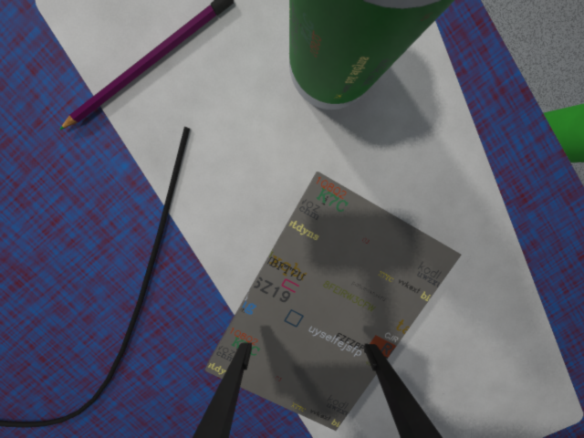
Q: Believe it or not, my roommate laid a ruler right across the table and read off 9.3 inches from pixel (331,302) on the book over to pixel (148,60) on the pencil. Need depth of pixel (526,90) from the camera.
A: 7.8 inches
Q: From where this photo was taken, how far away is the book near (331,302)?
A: 8.5 inches
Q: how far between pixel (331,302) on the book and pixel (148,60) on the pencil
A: 9.3 inches
